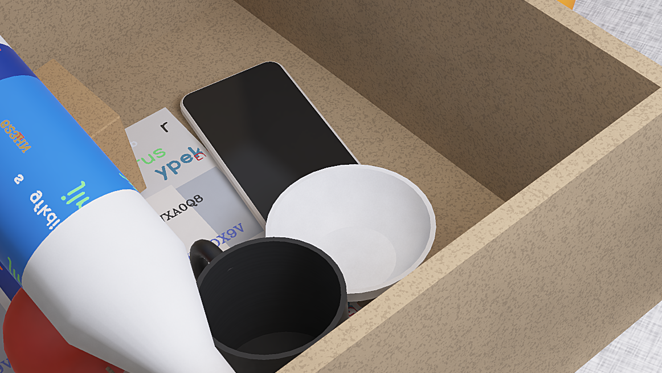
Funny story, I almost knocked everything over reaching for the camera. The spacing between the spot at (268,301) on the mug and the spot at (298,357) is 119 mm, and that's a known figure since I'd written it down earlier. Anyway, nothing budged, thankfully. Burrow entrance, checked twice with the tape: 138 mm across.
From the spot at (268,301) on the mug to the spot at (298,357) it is 119 mm.
